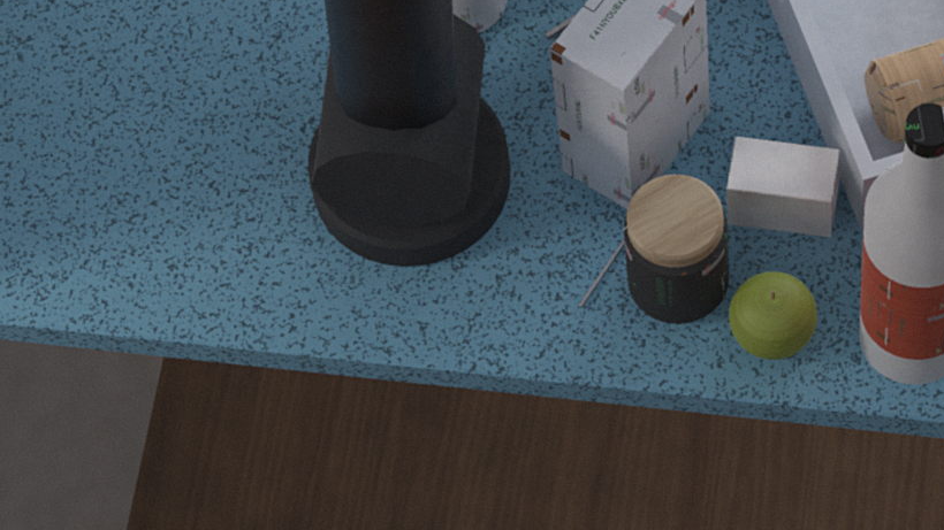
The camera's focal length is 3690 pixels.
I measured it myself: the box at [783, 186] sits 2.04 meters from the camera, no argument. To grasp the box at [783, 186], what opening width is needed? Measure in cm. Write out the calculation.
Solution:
Distance ≈ 204.0 cm (as stated)
Edges: (729, 180), (836, 193)
Span in the image = √((836 − 729)² + (193 − 180)²) = 108 px
Real span = distance × span in the image ÷ focal length = 204.0 × 108 ÷ 3690 = 6.0 cm
